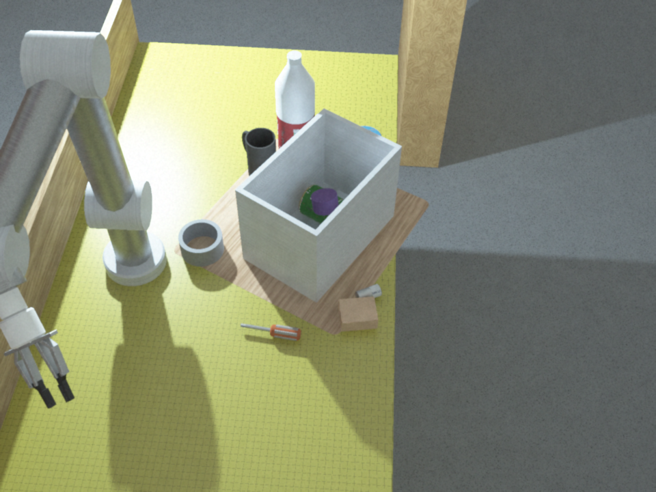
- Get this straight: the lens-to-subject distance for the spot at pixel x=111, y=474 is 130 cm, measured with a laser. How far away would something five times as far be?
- Going by the figure you gave, it's 650 cm.
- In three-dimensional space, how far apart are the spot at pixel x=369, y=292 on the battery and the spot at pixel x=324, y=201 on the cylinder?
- As the crow flies, the spot at pixel x=369, y=292 on the battery to the spot at pixel x=324, y=201 on the cylinder is 20 cm.
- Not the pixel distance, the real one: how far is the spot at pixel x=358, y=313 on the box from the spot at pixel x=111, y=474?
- The vector from the spot at pixel x=358, y=313 on the box to the spot at pixel x=111, y=474 has a length of 52 cm.
